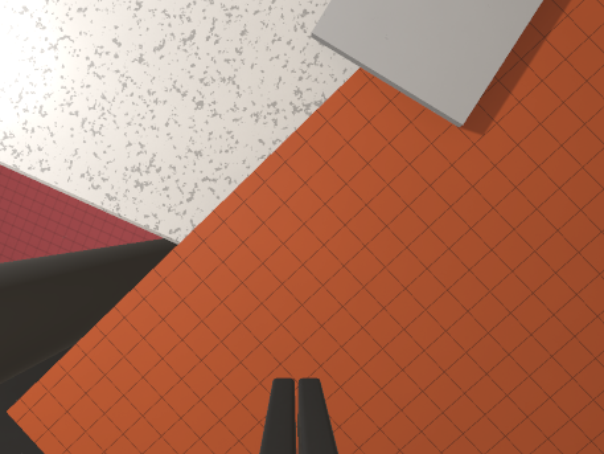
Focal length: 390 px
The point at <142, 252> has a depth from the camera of 49.7 centimetres.
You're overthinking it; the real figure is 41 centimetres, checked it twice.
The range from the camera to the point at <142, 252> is 41 centimetres.
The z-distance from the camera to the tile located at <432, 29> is 14.6 centimetres.
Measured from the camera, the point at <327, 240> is 15.4 centimetres away.
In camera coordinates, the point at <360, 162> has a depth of 15.2 centimetres.
